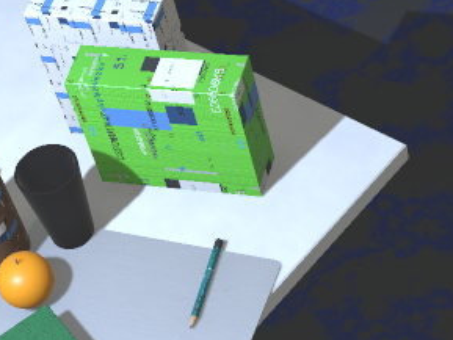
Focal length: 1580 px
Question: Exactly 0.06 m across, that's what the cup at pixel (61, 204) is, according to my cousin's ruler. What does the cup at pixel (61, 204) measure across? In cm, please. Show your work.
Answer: Real size ≈ 6.0 cm (from the question)
No estimate is needed, so the answer is 6.0 cm.
